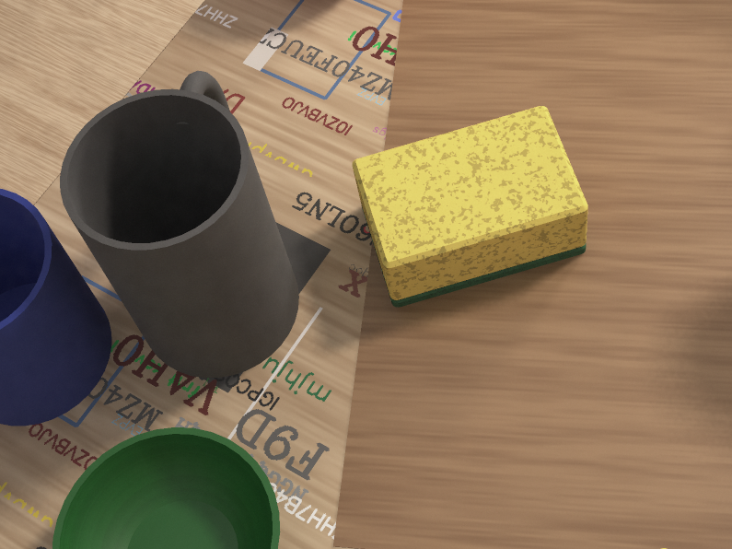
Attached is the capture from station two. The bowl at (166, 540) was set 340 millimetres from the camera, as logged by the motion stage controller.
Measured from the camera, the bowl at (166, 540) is 340 millimetres away.
